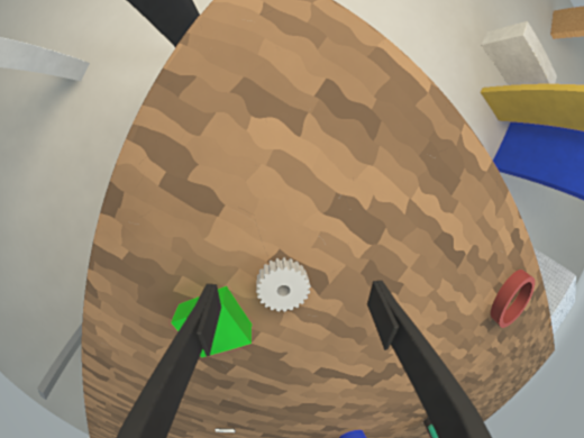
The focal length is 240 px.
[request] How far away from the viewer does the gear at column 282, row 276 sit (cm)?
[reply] 18.3
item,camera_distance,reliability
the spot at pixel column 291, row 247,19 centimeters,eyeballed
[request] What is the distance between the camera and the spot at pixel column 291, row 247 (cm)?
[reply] 19.3
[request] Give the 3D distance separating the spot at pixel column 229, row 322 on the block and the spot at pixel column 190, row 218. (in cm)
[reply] 8.9
